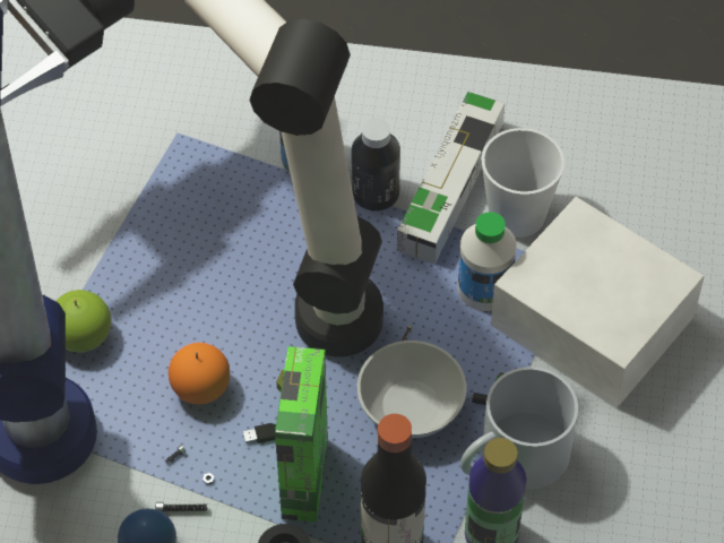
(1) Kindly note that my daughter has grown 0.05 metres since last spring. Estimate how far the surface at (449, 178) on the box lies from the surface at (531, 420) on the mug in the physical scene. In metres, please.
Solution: Approximately 0.29 metres.
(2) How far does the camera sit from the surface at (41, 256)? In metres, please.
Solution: It's about 2.12 metres away.
